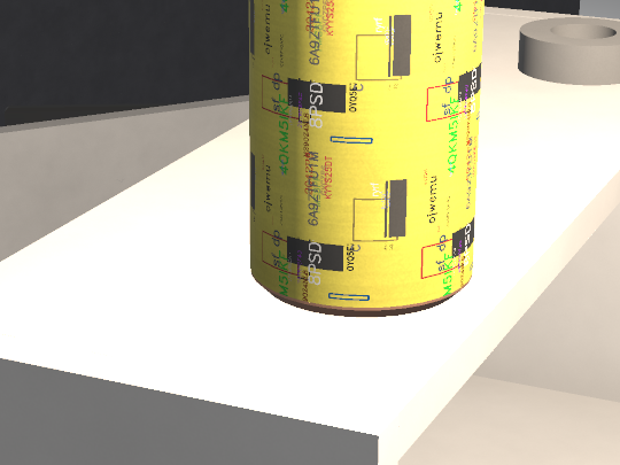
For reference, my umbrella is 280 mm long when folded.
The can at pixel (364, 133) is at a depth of 514 mm.
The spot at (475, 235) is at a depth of 611 mm.
